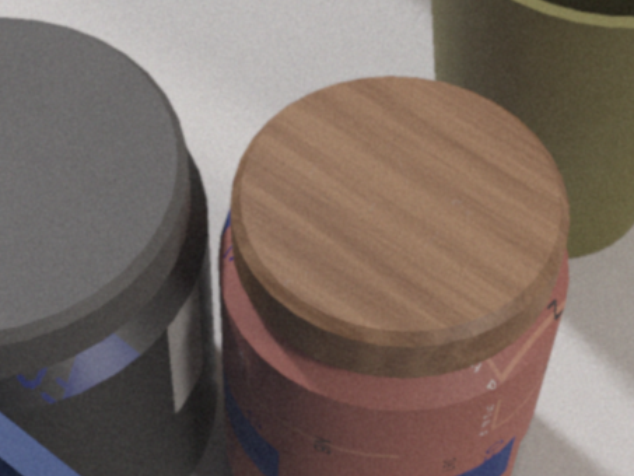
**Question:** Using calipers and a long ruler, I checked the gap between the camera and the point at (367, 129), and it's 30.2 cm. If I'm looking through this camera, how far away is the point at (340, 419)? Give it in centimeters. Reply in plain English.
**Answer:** The camera is 29.4 cm from the point at (340, 419).

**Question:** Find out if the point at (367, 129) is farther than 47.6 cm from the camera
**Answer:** No.

